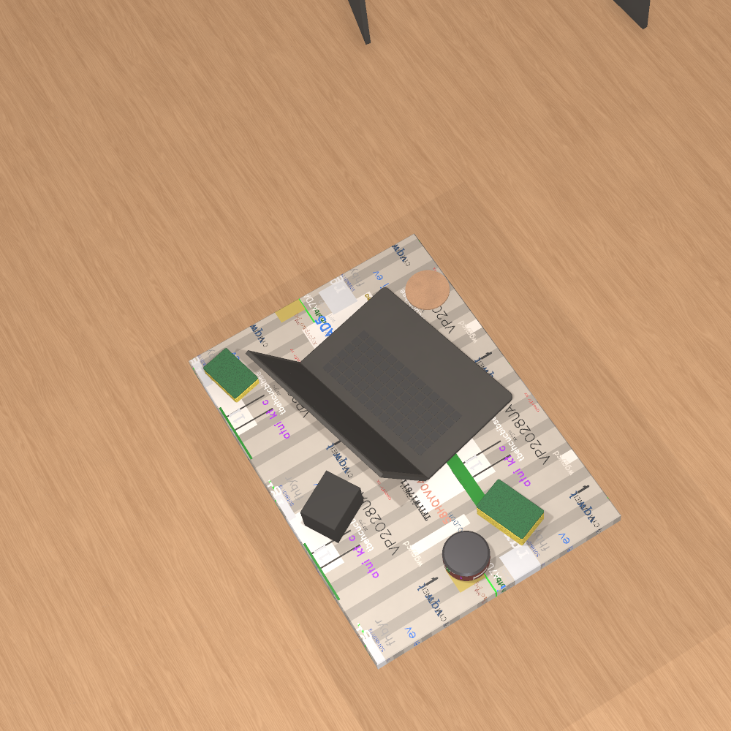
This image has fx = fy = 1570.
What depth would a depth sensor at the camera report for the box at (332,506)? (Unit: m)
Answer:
2.79
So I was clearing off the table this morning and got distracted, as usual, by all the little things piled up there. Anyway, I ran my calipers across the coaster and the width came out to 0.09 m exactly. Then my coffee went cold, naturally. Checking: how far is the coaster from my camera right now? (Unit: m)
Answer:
3.21
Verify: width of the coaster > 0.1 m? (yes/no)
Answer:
no
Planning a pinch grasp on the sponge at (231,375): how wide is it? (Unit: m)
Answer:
0.07
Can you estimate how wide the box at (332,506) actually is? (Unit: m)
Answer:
0.09
